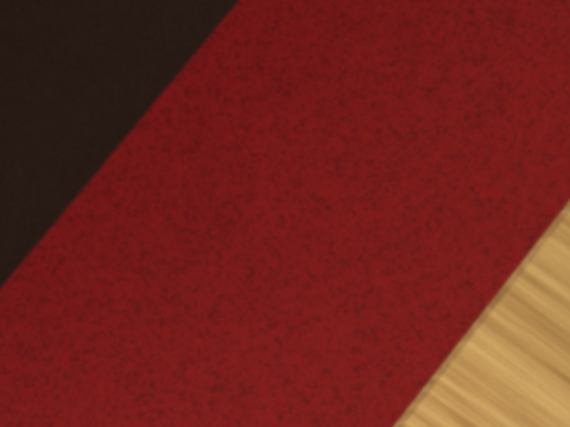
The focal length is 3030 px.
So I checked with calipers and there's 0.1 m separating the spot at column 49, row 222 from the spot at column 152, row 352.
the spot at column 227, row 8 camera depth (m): 1.8
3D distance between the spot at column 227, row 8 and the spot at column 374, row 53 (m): 0.1
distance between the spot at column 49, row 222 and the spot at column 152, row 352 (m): 0.1
